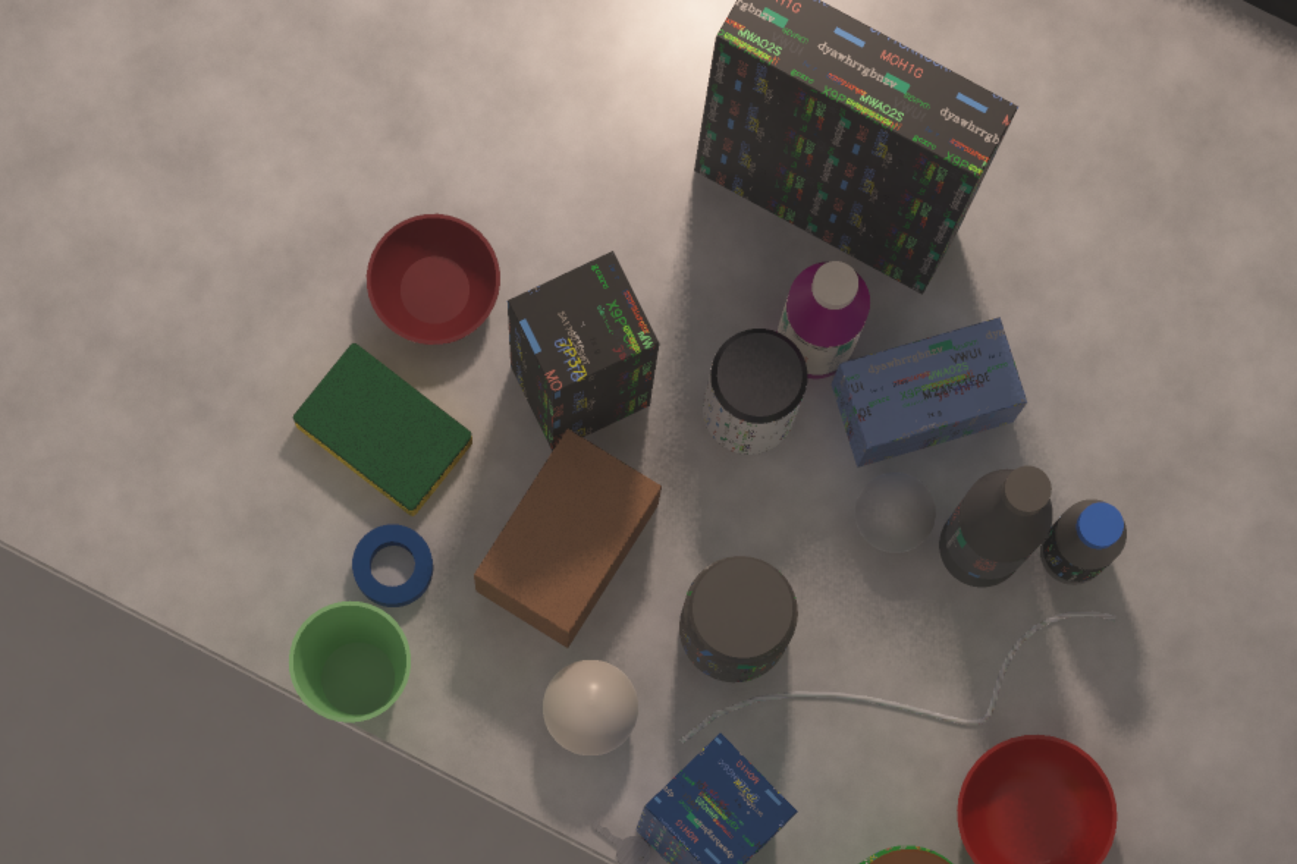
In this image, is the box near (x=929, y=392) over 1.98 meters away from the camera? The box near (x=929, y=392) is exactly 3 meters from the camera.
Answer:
yes
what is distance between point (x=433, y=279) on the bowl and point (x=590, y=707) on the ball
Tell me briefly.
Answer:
0.45 meters
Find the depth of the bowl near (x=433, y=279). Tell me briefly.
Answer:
3.11 meters from the camera.
